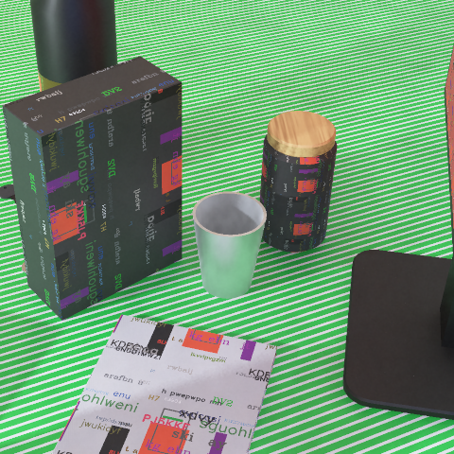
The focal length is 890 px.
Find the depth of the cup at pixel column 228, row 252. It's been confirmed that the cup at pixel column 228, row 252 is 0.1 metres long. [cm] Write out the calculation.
Actual span ≈ 10.0 cm (as stated)
Opposite edges: (226, 192), (241, 295)
Span in the image = √((241 - 226)² + (295 - 192)²) = 104 px
Distance = focal length · actual span / span in the image = 890 · 10.0 / 104 = 85.6 cm
